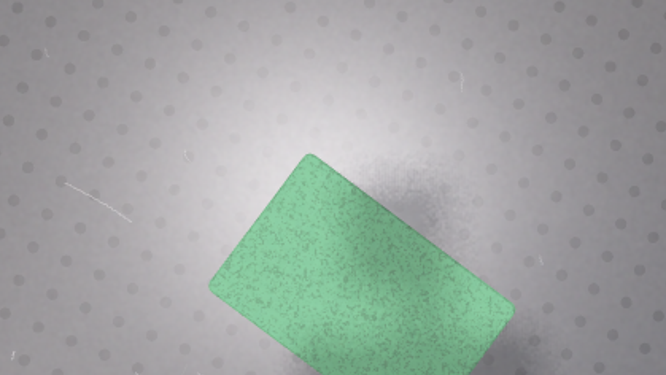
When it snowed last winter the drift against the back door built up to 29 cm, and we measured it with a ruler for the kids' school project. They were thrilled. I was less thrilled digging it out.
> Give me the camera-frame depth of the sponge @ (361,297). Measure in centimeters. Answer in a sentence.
The distance between the lens and the sponge @ (361,297) is 23 cm.
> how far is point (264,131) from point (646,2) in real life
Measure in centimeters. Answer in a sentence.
The direct distance between point (646,2) and point (264,131) works out to 19 cm.
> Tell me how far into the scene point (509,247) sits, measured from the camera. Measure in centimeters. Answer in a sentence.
Relative to the camera, point (509,247) sits at a depth of 27 cm.
